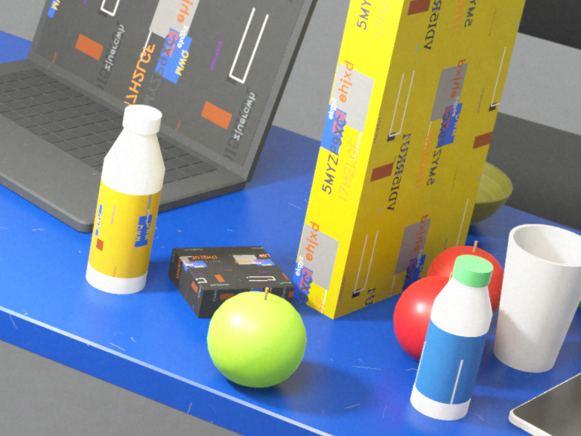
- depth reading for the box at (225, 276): 168 centimetres
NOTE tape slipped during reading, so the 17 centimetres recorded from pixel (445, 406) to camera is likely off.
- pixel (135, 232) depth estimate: 165 centimetres
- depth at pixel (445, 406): 158 centimetres
